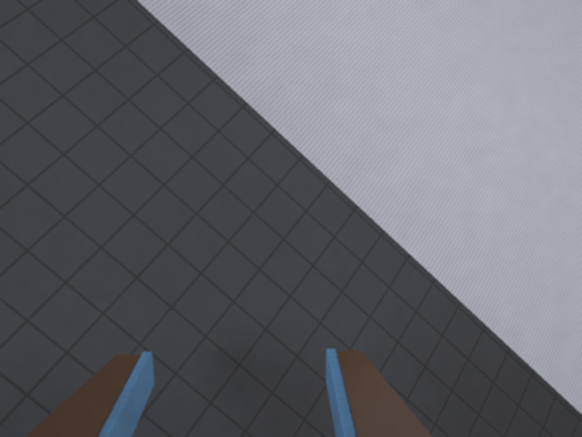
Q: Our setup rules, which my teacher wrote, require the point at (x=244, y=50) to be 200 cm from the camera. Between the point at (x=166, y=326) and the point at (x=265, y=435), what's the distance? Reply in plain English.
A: The distance is about 4.7 cm.
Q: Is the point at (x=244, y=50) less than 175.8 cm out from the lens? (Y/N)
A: Y
